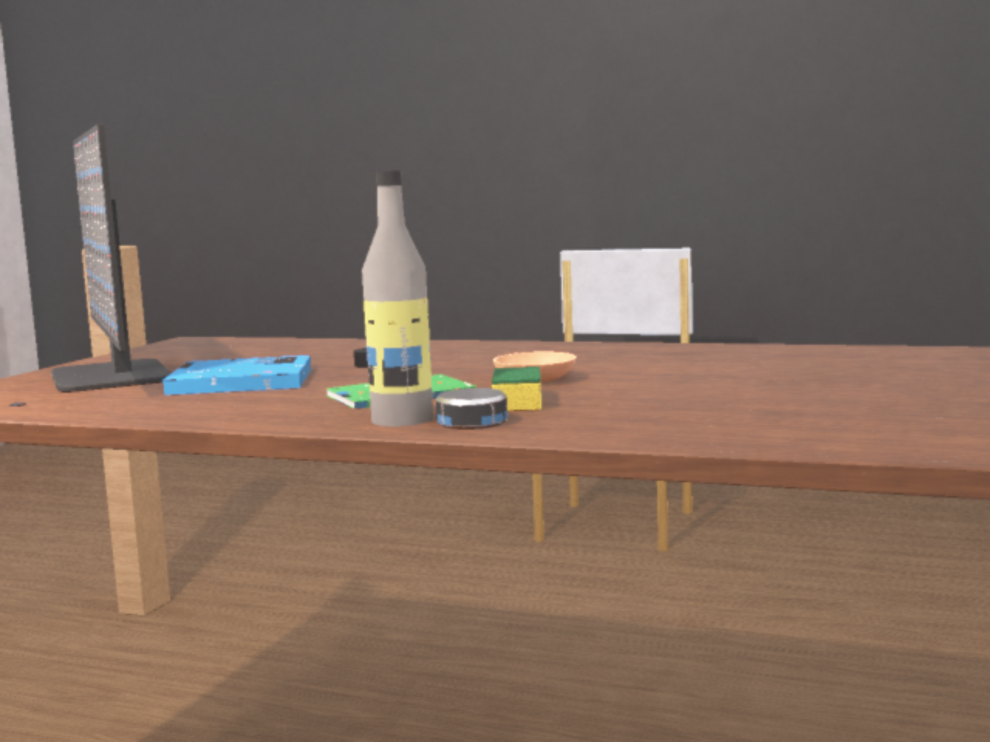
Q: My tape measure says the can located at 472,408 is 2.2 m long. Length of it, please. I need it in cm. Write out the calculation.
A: 2.2 m can't be right, so I'll go by the picture.
Depth ≈ 134.3 cm
Opposite edges: (436, 408), (506, 408)
Size in pixels = 506 - 436 = 70 px
Focal length ≈ 1140 px
Actual size = depth · size in pixels / focal length = 134.3 · 70 / 1140 = 8.2 cm
